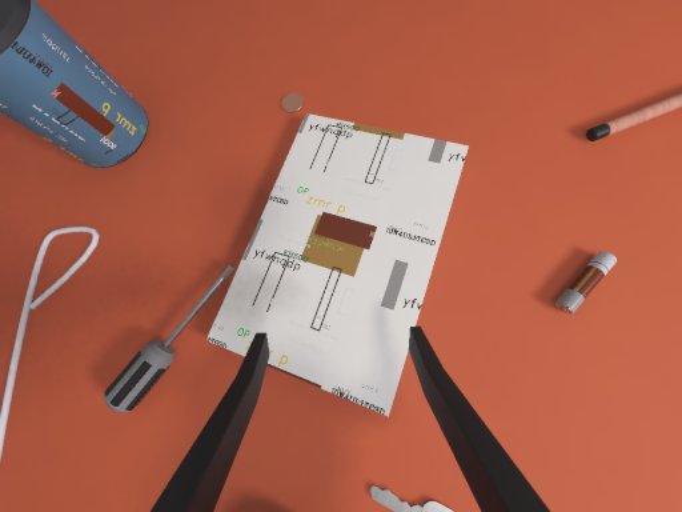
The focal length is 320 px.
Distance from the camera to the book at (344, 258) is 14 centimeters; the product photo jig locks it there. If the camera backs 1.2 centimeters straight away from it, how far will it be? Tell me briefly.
Going by the figure you gave, it's 15.2 centimeters.
